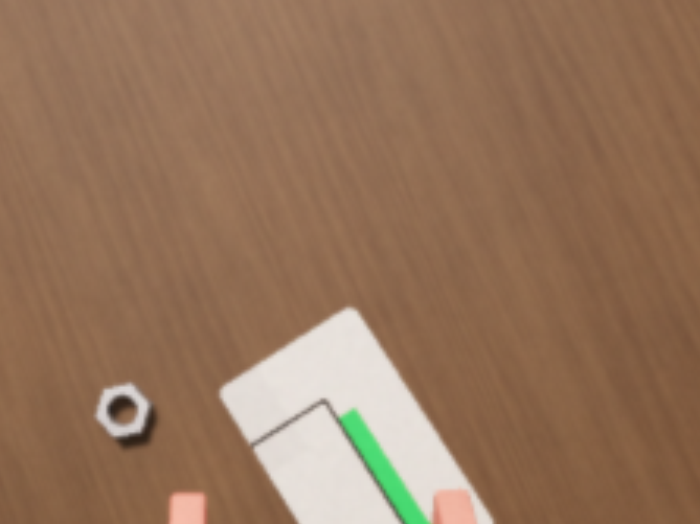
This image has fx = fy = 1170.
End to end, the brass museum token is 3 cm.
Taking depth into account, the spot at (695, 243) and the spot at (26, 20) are 24 cm apart.
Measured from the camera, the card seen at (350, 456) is 38.9 cm away.
